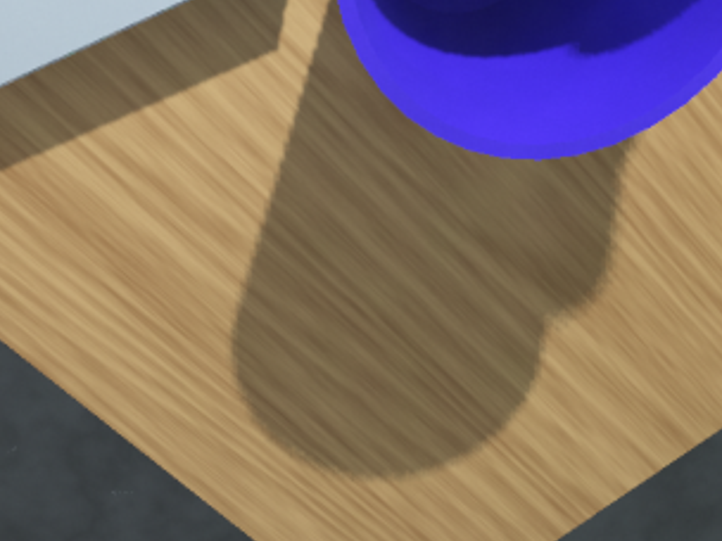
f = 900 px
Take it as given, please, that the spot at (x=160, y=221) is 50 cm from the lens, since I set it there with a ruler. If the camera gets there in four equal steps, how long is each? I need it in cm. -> 12.5 centimeters
